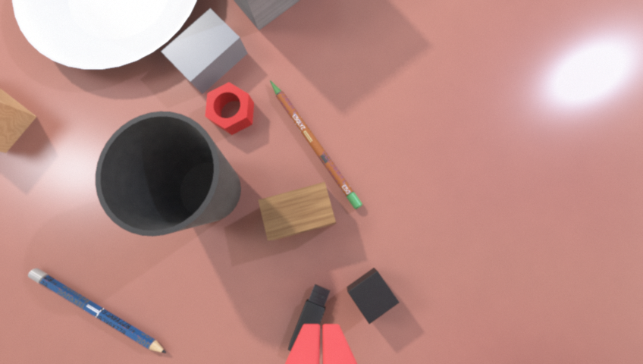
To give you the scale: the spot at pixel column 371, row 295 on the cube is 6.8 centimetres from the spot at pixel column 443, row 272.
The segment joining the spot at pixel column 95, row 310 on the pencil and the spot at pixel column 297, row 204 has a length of 19 centimetres.
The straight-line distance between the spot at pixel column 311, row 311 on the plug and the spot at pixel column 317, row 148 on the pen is 13.3 centimetres.
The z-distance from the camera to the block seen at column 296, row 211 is 25.4 centimetres.
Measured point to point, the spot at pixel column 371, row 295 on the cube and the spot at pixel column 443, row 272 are 6.8 centimetres apart.
